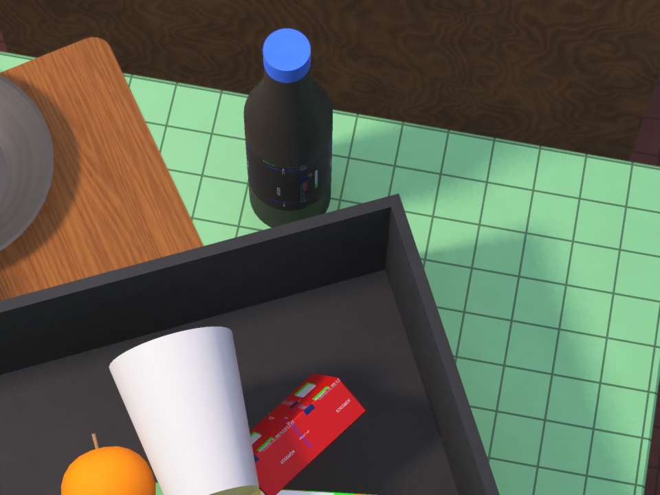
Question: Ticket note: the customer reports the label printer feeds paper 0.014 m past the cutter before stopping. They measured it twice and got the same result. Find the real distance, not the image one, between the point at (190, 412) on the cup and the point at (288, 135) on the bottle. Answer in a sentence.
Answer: In the real scene, the point at (190, 412) on the cup and the point at (288, 135) on the bottle are separated by 0.2 m, point to point.

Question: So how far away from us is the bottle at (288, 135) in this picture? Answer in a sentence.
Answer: The distance between the lens and the bottle at (288, 135) is 1.35 m.

